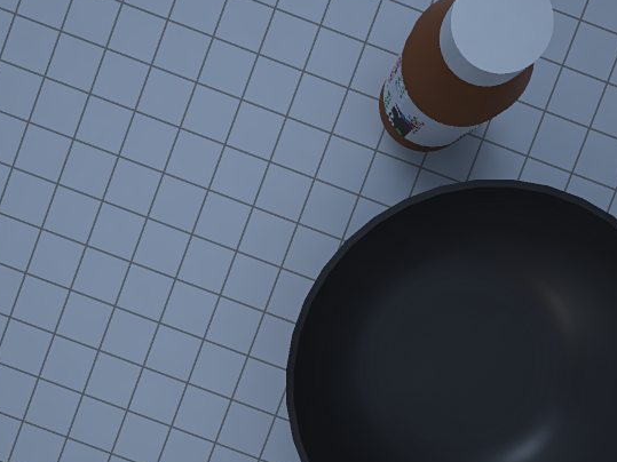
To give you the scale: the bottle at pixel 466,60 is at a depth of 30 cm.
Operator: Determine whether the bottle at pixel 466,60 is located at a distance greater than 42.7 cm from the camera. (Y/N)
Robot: N.
